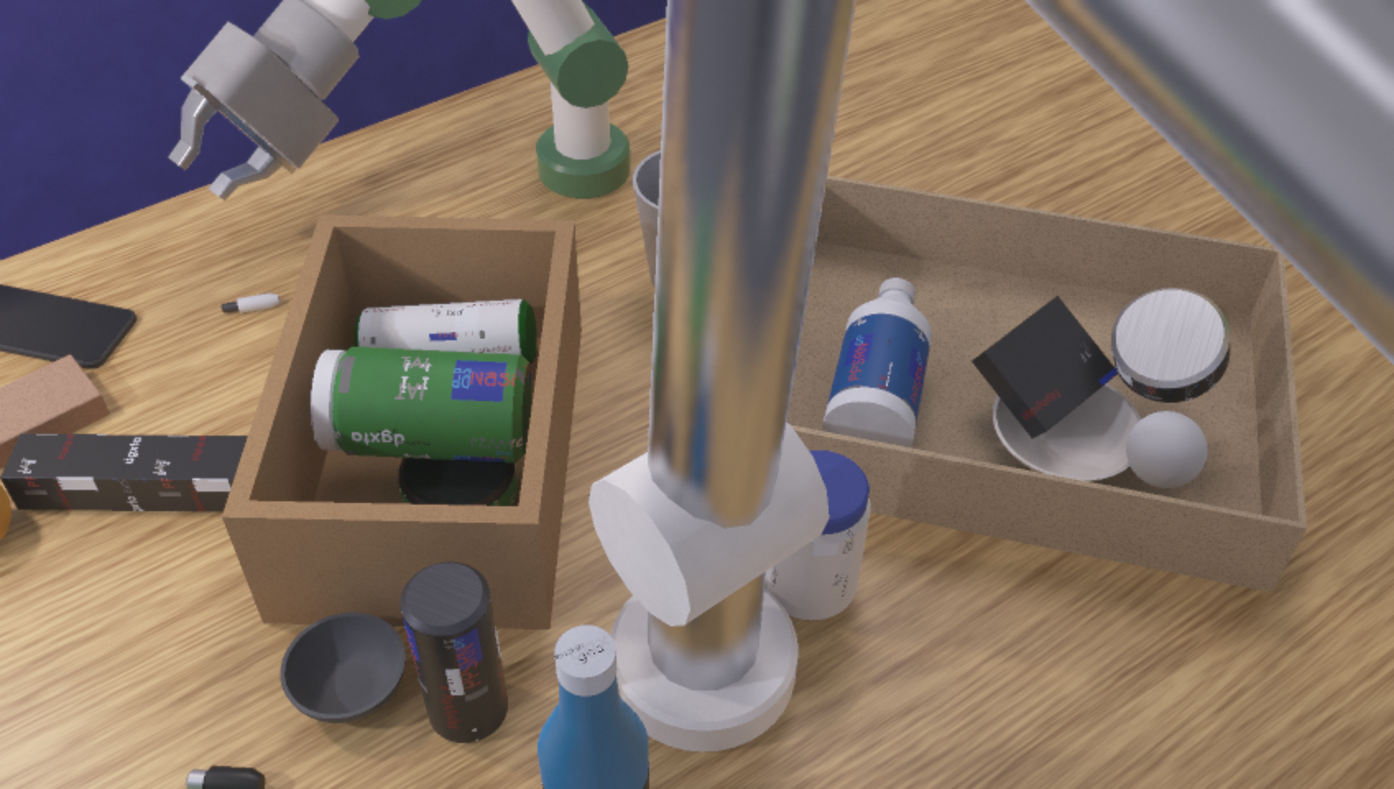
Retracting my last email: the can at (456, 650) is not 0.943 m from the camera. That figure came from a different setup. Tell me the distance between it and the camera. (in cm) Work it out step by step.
True span ≈ 5.1 cm
Edge pixels: (414, 659), (498, 645)
Span in pixels = √((498 - 414)² + (659 - 645)²) = 85 px
Focal length ≈ 1350 px
Distance from the camera = focal length · true span / span in pixels = 1350 · 5.1 / 85 = 81.0 cm
